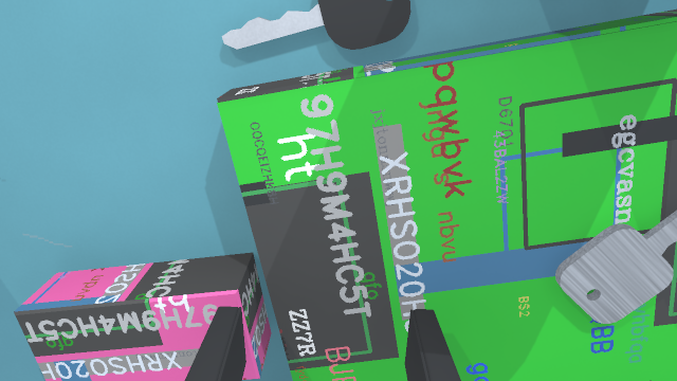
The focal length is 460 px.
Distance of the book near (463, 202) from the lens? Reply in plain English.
5 inches from the camera.
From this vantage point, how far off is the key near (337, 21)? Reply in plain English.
4.8 inches, roughly.
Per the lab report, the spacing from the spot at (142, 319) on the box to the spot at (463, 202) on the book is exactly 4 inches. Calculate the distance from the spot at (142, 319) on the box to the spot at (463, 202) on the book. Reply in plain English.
It comes to 4 inches.
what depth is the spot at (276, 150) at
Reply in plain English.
Depth: 4.9 inches.
